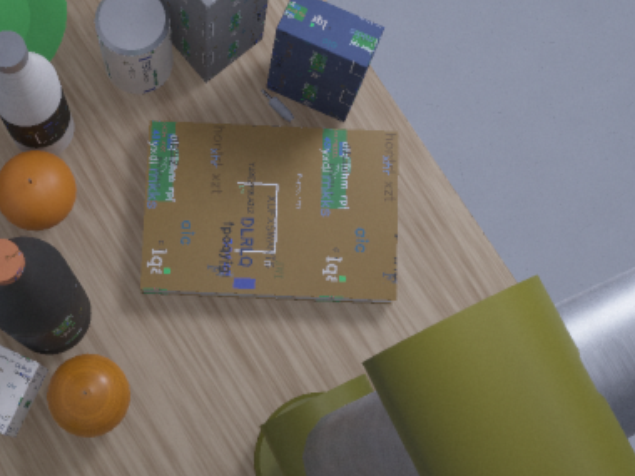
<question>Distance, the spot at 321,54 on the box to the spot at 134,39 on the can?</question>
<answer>164 mm</answer>
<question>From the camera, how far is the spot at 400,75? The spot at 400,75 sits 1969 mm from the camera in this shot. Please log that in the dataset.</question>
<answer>1969 mm</answer>
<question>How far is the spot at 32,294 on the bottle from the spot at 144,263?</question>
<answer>221 mm</answer>
